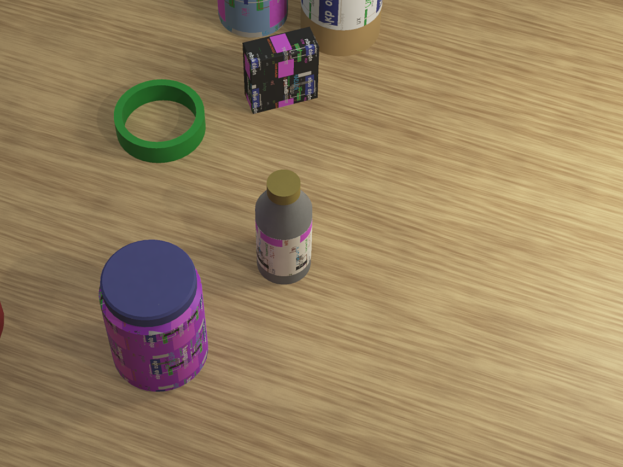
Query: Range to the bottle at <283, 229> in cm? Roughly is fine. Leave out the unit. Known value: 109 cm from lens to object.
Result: 109
